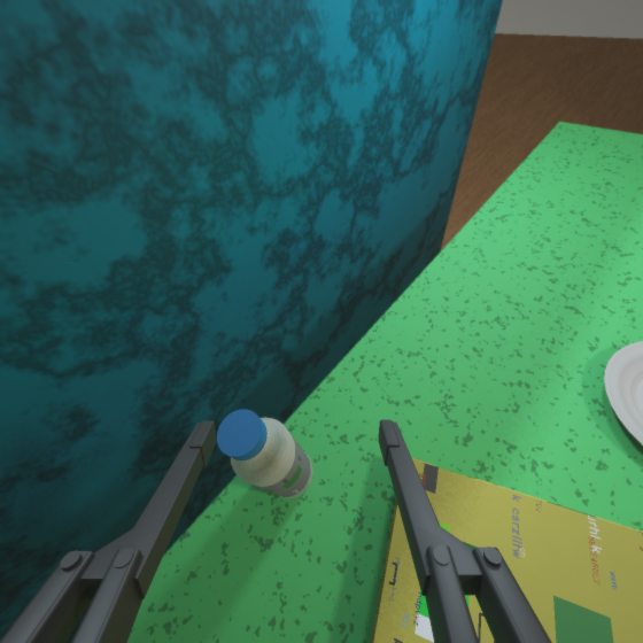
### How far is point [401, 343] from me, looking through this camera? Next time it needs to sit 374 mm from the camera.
About 393 mm

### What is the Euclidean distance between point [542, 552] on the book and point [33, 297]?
About 481 mm

